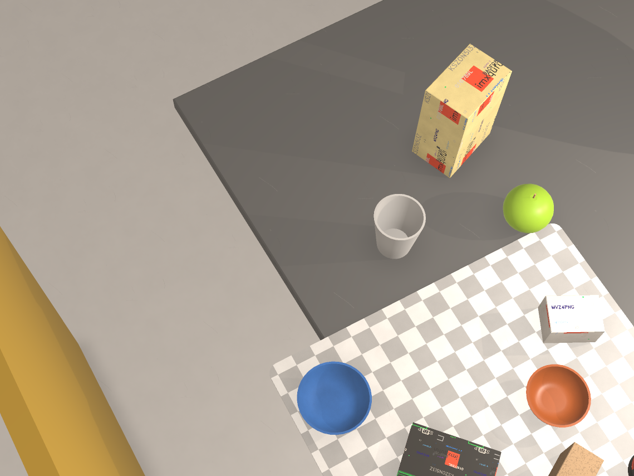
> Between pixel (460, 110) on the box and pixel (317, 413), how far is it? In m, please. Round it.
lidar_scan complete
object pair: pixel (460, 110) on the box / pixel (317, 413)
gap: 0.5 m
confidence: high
0.5 m
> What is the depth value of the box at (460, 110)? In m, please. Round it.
1.4 m
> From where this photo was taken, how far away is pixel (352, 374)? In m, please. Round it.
1.3 m
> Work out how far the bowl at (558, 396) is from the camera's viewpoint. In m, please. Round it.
1.4 m
